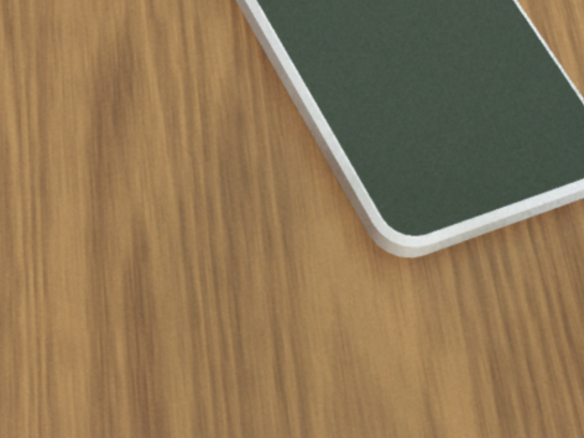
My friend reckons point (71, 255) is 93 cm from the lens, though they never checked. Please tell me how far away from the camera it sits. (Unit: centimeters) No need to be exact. 35 cm.
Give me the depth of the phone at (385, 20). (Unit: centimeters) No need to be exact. About 39 cm.
